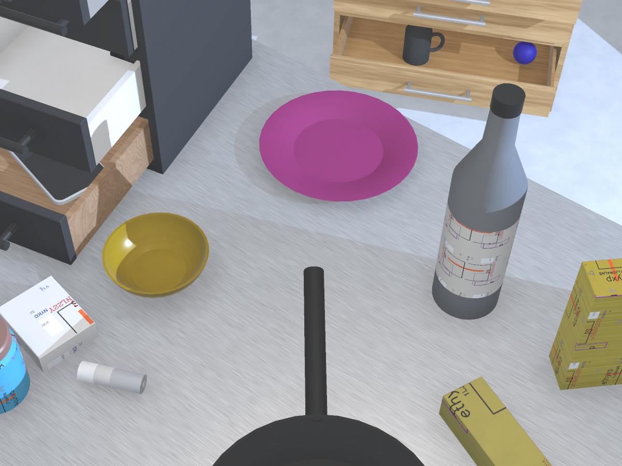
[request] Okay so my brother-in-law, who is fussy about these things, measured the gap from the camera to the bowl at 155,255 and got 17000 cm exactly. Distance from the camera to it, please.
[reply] That 17000 cm doesn't fit this picture. I'd estimate 117 cm.
